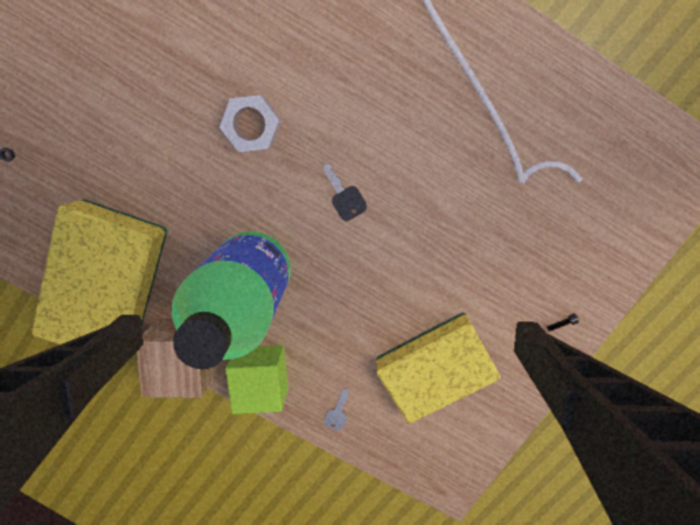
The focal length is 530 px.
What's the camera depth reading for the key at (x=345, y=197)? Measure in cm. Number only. 42.3
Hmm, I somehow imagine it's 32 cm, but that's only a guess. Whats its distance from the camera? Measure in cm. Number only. 42.3
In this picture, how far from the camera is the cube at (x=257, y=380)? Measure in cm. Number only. 42.6
